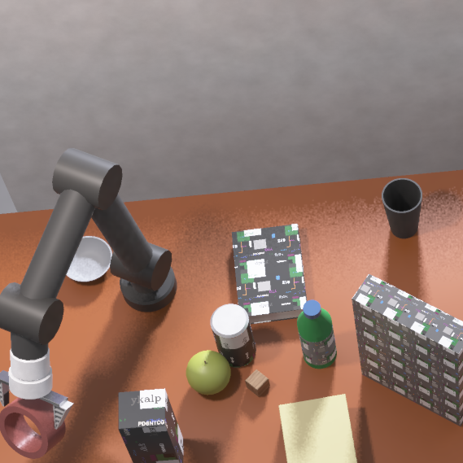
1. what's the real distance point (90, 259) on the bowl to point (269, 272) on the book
Somewhere around 34 centimetres.
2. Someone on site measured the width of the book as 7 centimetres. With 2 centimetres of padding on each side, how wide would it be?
Going by the figure you gave, it's 11 centimetres.
